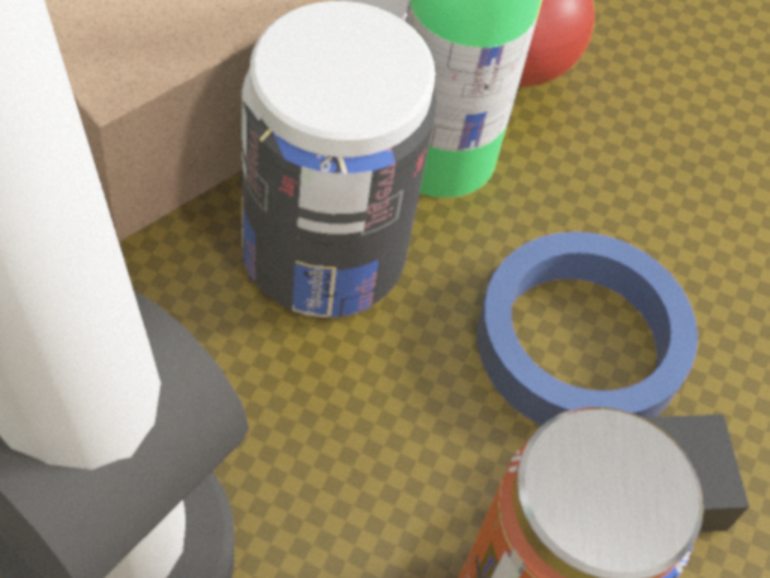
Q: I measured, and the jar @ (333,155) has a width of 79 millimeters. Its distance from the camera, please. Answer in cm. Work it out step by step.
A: Real size ≈ 7.9 cm, as given
Edge pixels: (243, 159), (425, 159)
Apparent size = 425 - 243 = 182 px
Focal length ≈ 1220 px
Distance = focal length × real size / apparent size = 1220 × 7.9 / 182 = 53.0 cm
